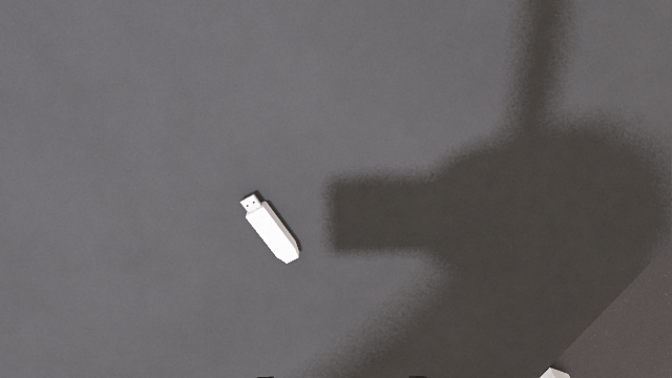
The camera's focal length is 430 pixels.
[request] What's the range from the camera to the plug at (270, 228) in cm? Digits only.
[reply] 20.6
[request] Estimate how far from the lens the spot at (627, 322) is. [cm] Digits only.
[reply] 130.2
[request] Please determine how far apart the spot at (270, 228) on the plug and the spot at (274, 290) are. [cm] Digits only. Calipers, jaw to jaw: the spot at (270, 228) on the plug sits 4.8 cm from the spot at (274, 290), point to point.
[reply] 4.8
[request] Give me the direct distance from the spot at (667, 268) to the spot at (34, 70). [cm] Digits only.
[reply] 160.6
